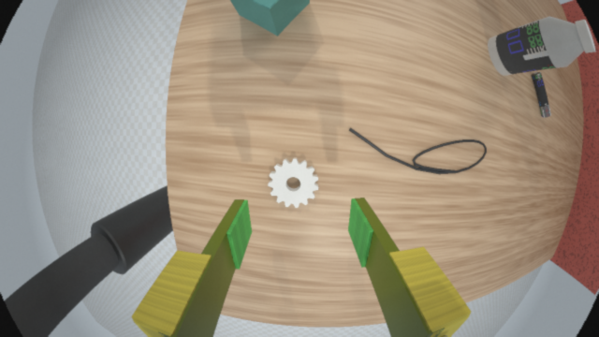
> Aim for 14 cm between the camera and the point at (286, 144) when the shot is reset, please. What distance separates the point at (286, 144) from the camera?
16.7 cm
